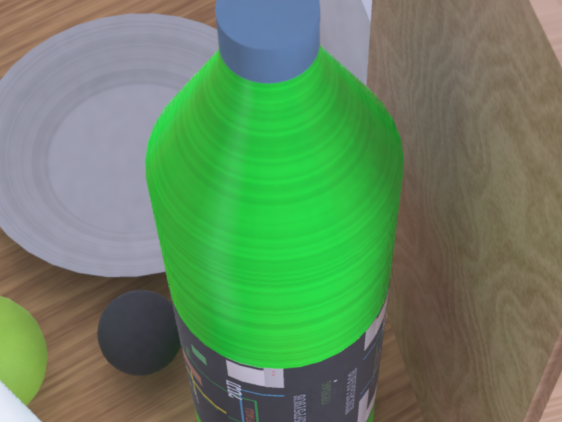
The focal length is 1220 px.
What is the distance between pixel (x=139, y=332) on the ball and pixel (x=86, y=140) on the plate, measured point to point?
Approx. 14.9 centimeters.
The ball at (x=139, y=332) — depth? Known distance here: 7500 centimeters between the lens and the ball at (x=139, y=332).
It looks closer to 59.4 centimeters, so I'd double-check that 7500 centimeters.
